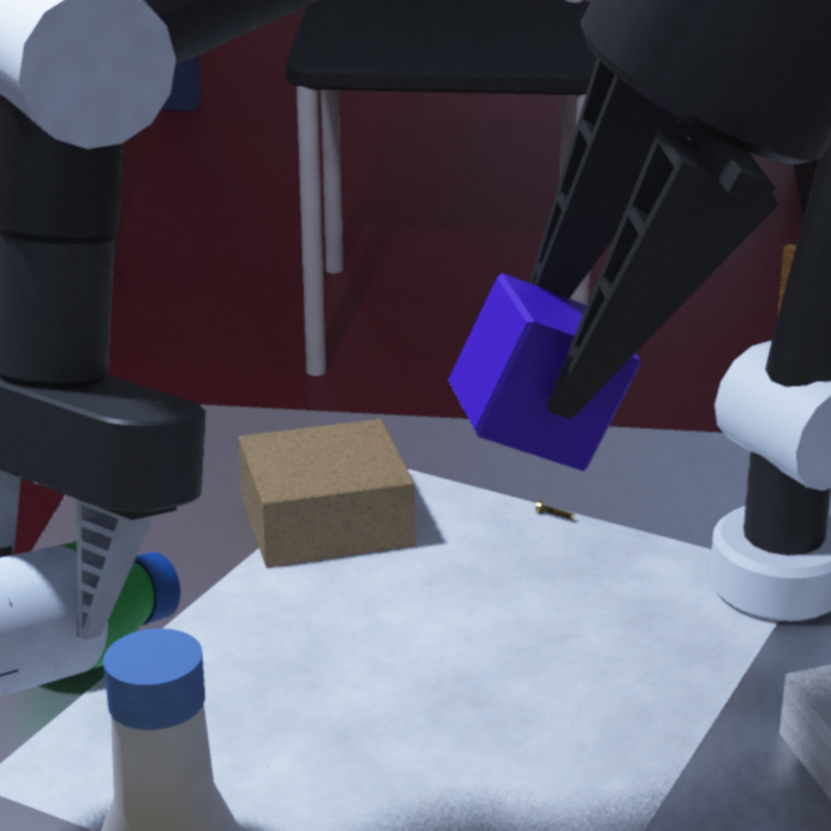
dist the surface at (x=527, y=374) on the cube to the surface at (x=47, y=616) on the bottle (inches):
13.5
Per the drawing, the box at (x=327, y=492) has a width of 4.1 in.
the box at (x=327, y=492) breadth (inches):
4.1
